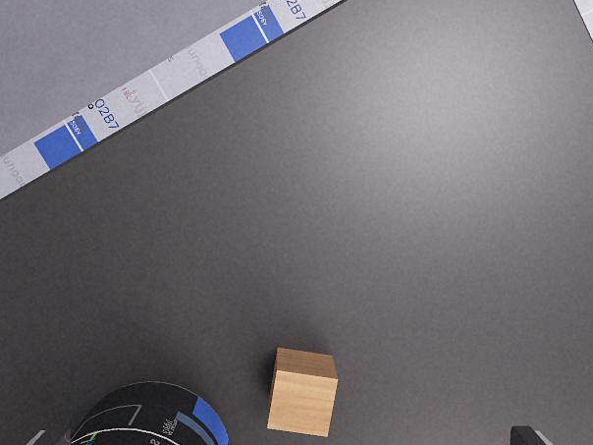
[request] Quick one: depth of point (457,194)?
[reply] 230 mm
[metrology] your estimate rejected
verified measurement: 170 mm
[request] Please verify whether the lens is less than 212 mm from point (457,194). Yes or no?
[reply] yes
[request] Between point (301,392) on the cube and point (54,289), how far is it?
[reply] 92 mm
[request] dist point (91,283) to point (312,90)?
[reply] 100 mm
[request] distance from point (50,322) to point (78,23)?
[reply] 321 mm
